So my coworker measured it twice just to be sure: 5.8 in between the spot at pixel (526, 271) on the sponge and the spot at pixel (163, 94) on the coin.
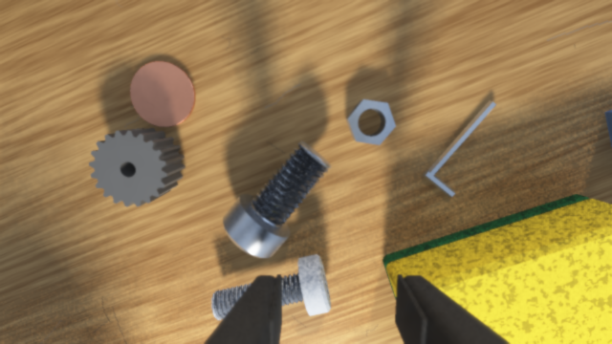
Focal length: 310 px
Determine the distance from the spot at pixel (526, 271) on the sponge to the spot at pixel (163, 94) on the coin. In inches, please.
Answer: 5.8
